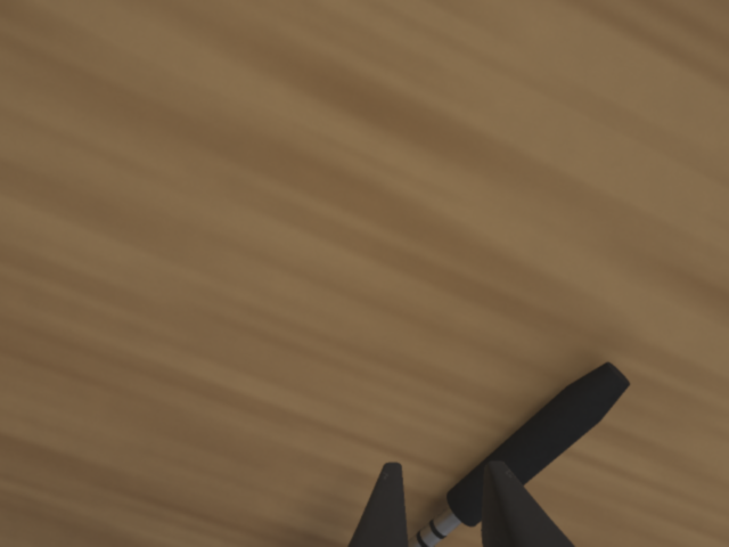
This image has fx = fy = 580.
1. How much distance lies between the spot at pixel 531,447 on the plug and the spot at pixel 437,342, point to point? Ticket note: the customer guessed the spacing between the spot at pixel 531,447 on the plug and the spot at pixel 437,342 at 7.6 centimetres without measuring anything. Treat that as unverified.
A string stretched from the spot at pixel 531,447 on the plug to the spot at pixel 437,342 would measure 2.2 centimetres.
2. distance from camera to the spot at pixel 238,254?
The camera depth at the spot at pixel 238,254 is 8.3 centimetres.
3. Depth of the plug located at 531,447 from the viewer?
Measured from the camera, the plug located at 531,447 is 8.9 centimetres away.
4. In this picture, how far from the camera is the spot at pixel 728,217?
The distance from the camera to the spot at pixel 728,217 is 7.9 centimetres.
